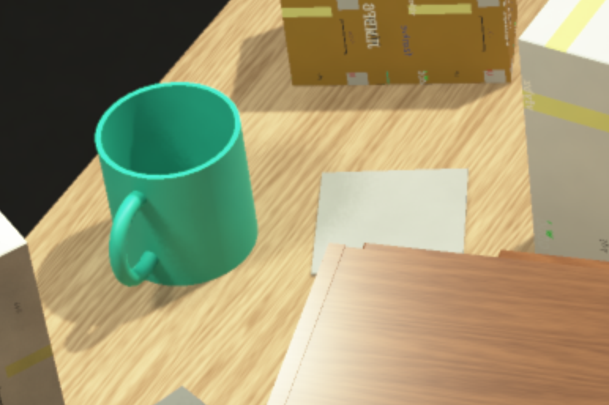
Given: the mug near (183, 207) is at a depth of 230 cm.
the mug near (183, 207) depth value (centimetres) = 230
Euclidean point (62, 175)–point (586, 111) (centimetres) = 212.9
